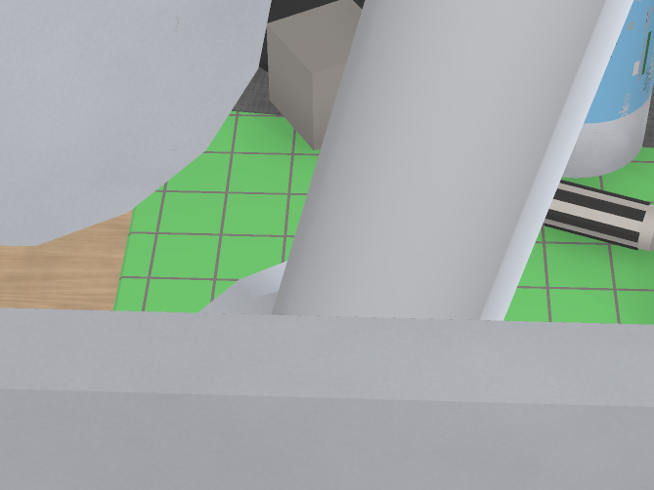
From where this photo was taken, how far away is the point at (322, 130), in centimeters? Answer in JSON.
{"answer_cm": 91.8}

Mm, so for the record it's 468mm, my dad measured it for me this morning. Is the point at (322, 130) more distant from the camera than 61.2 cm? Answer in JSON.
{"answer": false}

